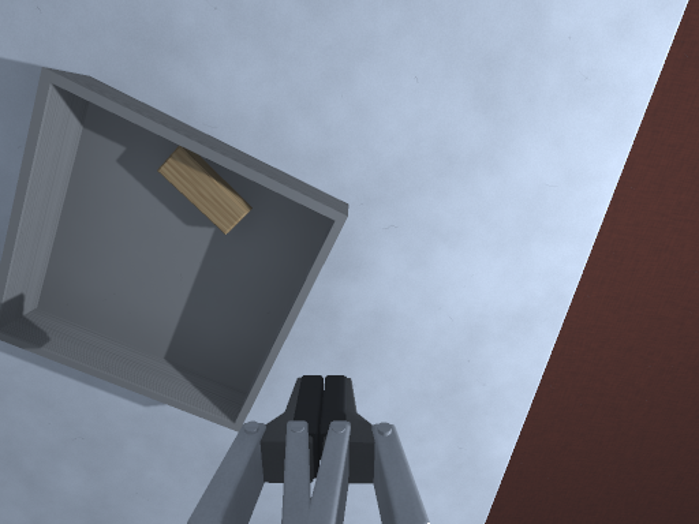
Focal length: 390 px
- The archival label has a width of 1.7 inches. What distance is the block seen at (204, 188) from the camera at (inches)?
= 8.1
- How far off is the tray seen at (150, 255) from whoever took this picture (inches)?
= 9.1
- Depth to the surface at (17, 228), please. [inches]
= 7.7
